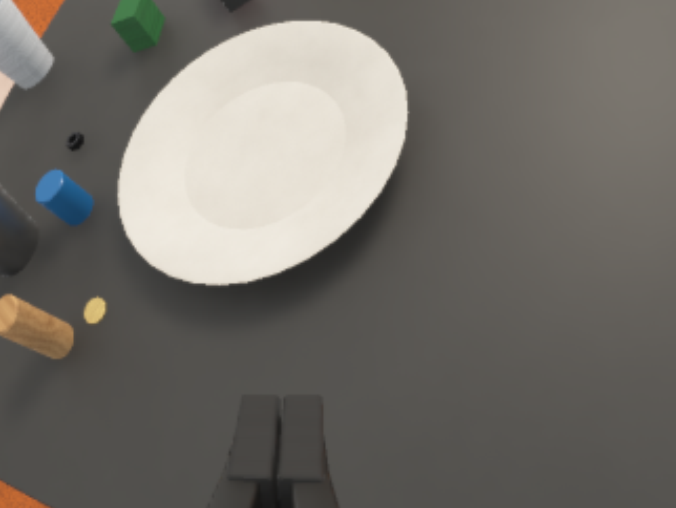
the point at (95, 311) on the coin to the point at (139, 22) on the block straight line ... 285 mm
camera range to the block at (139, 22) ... 489 mm
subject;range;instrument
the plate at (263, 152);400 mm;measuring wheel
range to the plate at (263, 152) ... 400 mm
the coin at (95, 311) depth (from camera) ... 391 mm
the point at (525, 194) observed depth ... 326 mm
